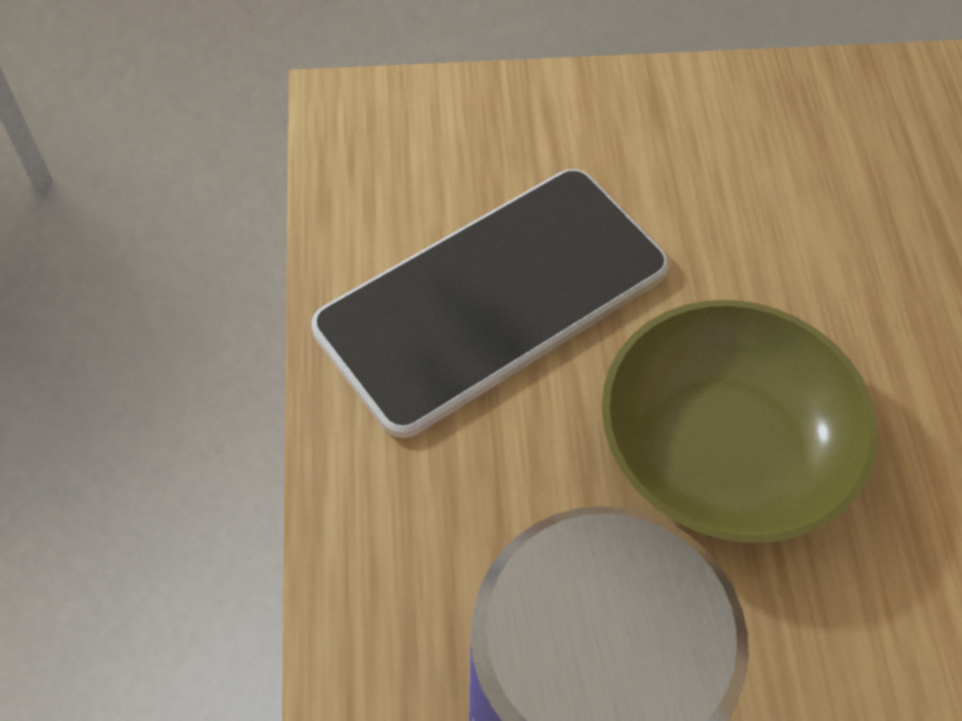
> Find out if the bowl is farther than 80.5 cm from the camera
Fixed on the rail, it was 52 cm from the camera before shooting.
No
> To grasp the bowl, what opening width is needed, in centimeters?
11.5
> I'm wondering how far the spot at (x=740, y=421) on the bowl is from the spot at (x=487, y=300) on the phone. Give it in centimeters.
12.6
